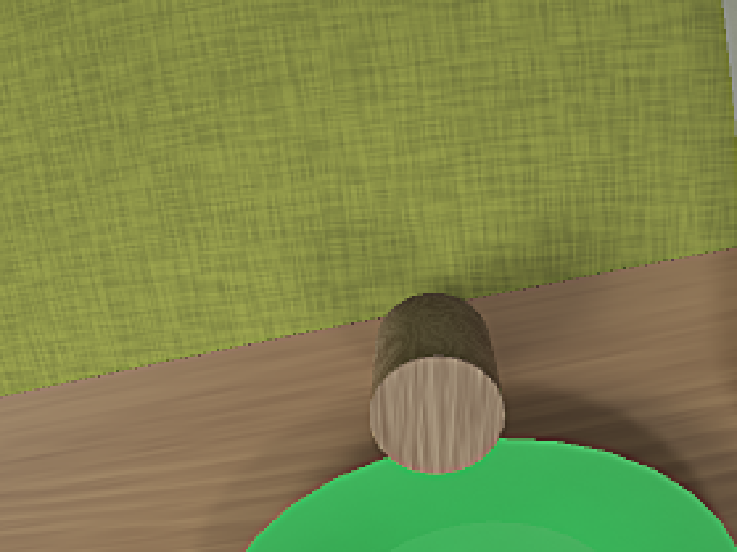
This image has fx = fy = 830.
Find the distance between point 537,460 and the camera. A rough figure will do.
roughly 24 cm
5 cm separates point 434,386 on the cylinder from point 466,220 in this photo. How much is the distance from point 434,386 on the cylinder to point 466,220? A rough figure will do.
5 cm
